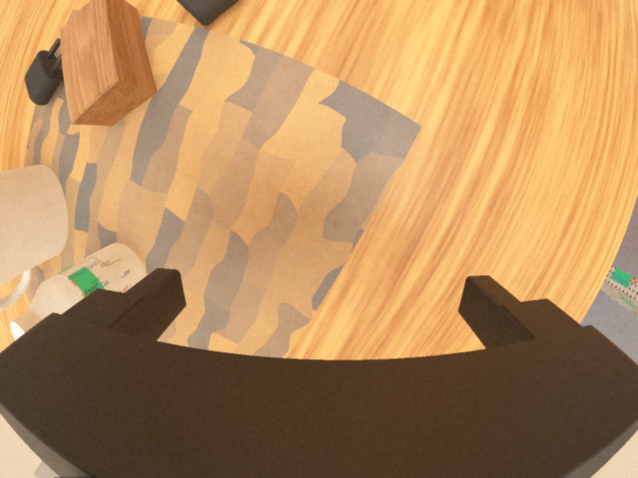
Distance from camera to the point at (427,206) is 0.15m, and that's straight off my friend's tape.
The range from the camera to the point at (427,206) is 0.15m.
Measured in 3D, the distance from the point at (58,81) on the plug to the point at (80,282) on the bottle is 0.163m.
